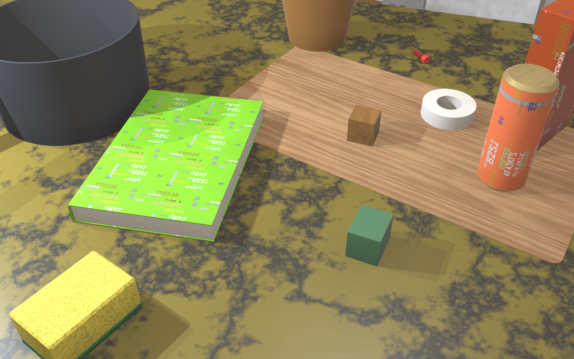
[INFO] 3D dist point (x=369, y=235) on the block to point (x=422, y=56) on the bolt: 403 mm.
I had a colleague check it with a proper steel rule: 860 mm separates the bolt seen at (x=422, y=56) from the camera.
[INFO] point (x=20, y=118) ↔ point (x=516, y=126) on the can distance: 562 mm.
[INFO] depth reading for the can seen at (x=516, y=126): 588 mm.
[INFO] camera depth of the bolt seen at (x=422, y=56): 860 mm.
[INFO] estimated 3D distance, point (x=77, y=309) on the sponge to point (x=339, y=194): 299 mm.
